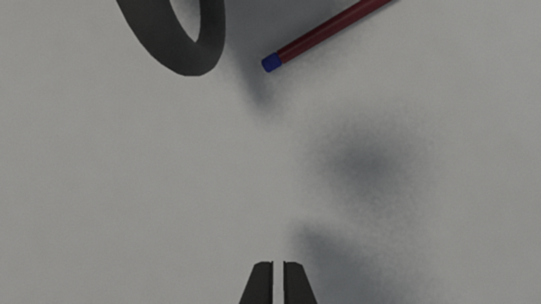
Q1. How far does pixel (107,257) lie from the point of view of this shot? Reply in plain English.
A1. Somewhere near 19.6 centimetres.

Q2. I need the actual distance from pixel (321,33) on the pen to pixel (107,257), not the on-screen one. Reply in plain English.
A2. My estimate is 19.2 centimetres.

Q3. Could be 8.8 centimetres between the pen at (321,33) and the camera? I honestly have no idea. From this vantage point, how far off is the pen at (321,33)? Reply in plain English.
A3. The pen at (321,33) sits about 13.5 centimetres away.

